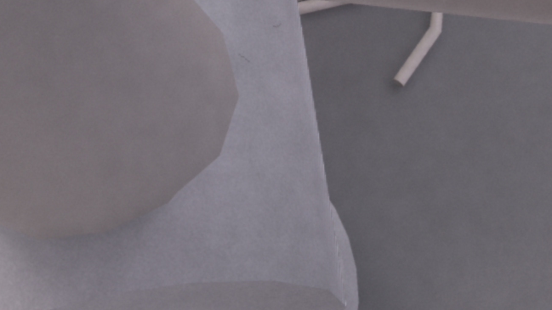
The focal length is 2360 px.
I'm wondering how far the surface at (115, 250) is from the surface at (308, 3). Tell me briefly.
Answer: About 11 inches.
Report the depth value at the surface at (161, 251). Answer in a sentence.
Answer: The surface at (161, 251) sits about 21 inches away.
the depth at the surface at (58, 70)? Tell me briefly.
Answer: Looks like 18 inches.
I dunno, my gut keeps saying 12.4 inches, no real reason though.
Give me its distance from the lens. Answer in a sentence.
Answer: I'd estimate 18 inches.
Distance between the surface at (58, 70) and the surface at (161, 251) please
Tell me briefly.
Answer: Looks like 3.5 inches.
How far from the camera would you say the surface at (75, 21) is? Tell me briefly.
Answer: Maybe 17.8 inches.
